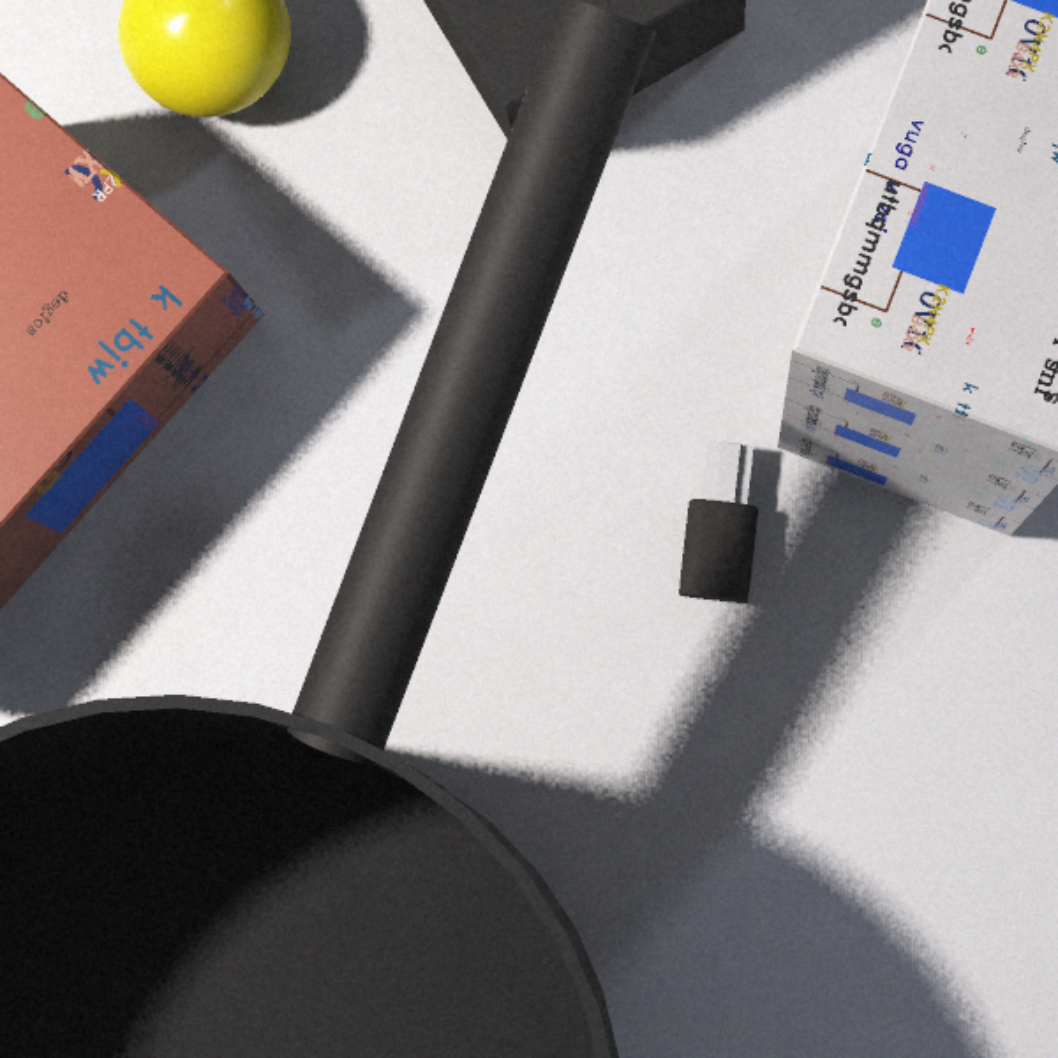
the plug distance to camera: 85.6 centimetres
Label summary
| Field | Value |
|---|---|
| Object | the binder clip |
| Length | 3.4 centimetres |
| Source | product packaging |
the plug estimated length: 3.9 centimetres
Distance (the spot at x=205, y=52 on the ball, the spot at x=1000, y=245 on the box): 23.5 centimetres
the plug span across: 1.7 centimetres
